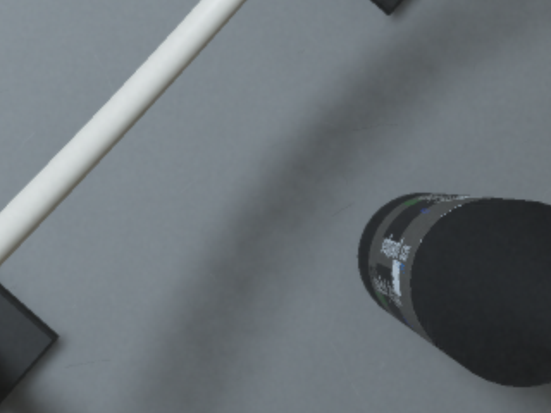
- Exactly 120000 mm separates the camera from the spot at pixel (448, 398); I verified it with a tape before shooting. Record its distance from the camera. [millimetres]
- 120000 mm can't be right. It looks like about 622 mm.
